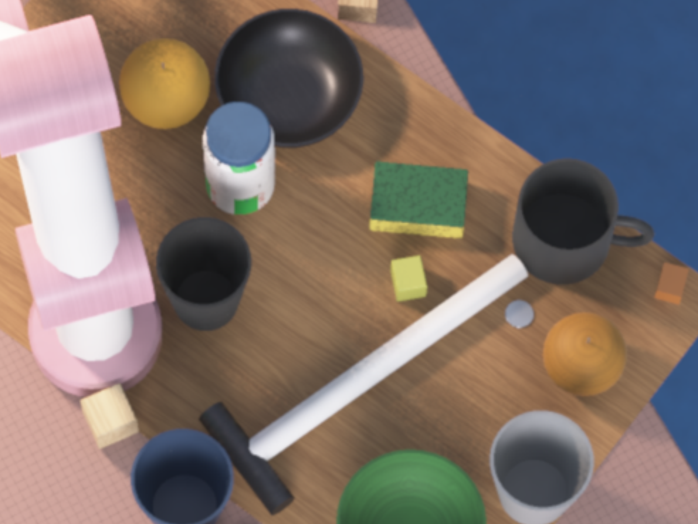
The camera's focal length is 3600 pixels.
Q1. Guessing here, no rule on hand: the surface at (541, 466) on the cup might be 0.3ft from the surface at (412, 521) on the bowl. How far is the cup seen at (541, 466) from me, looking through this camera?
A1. The z-distance from the camera to the cup seen at (541, 466) is 10.6ft.

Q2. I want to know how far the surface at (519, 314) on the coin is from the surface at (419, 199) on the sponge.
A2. Measured point to point, the surface at (519, 314) on the coin and the surface at (419, 199) on the sponge are 0.5ft apart.

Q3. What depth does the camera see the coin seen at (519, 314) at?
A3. The scene depth at the coin seen at (519, 314) is 10.8ft.

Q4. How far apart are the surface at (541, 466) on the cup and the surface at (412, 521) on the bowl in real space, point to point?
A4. In the real scene, the surface at (541, 466) on the cup and the surface at (412, 521) on the bowl are separated by 0.4ft, point to point.

